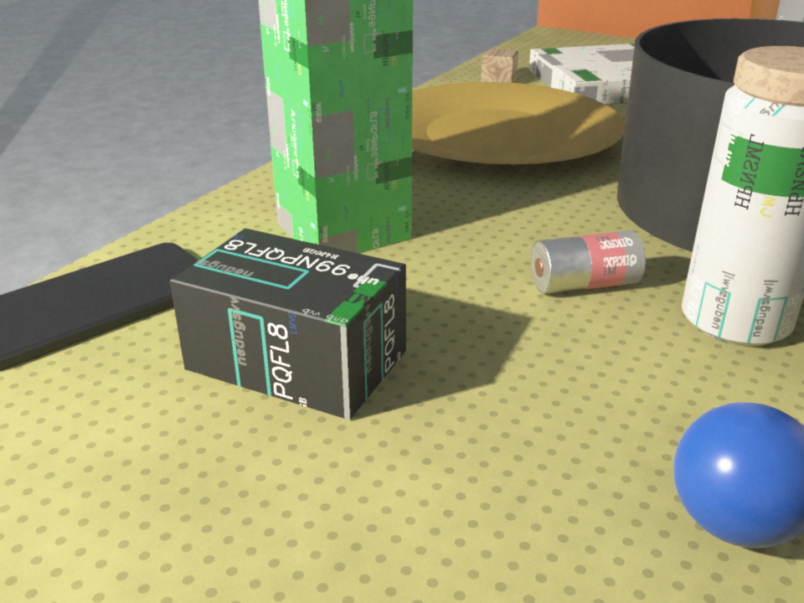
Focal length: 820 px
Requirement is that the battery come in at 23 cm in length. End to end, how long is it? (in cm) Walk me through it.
Depth ≈ 49.6 cm
Edge pixels: (531, 268), (644, 256)
Size in pixels = √((644 - 531)² + (268 - 256)²) = 114 px
True size = depth · size in pixels / focal length = 49.6 · 114 / 820 = 6.9 cm
